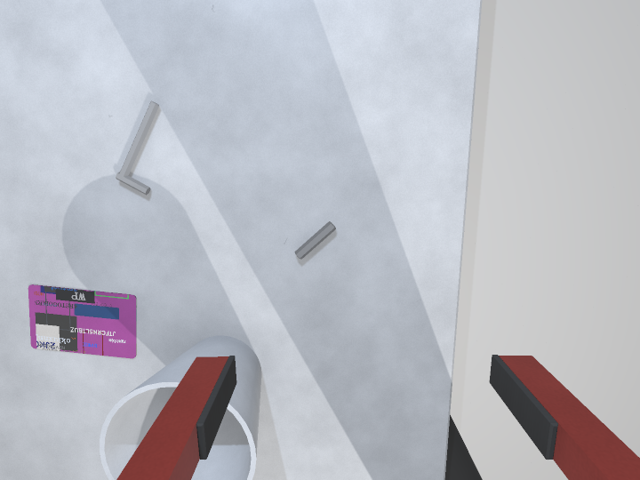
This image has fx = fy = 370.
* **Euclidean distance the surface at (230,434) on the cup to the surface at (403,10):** 12.7 inches
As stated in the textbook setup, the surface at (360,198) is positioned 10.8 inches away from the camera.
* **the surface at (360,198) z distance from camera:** 10.8 inches
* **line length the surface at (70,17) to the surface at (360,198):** 9.5 inches
